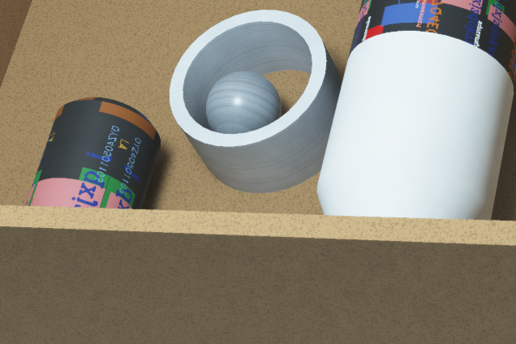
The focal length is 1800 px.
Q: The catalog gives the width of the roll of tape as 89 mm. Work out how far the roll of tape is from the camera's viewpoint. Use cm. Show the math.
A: Actual size ≈ 8.9 cm (given)
Opposite edges: (191, 143), (332, 61)
Apparent size = √((332 − 191)² + (143 − 61)²) = 163 px
Distance = focal length × actual size ÷ apparent size = 1800 × 8.9 ÷ 163 = 98.3 cm
